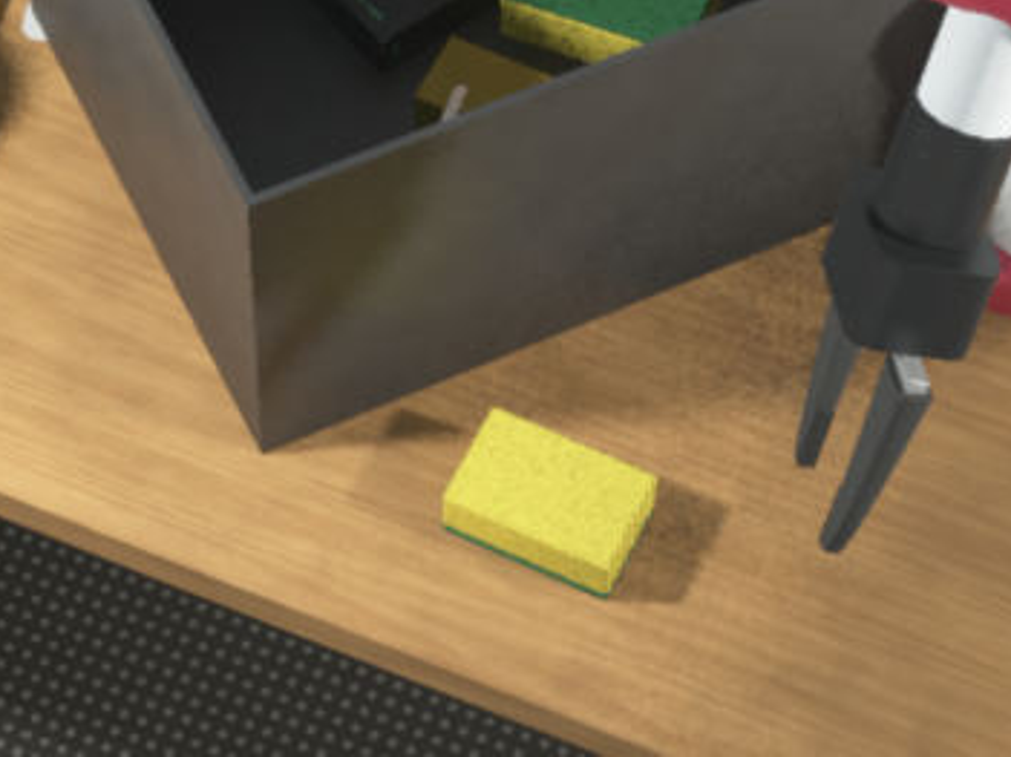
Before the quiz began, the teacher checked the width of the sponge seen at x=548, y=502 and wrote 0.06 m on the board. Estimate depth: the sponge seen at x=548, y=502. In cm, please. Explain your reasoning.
Physical size ~ 6.0 cm (as stated)
Endpoints: (522, 561), (575, 440)
Size in pixels = sqrt((575 - 522)**2 + (561 - 440)**2) = 132 px
Focal length ~ 3830 px
Distance = focal length * physical size / size in pixels = 3830 * 6.0 / 132 = 174.1 cm
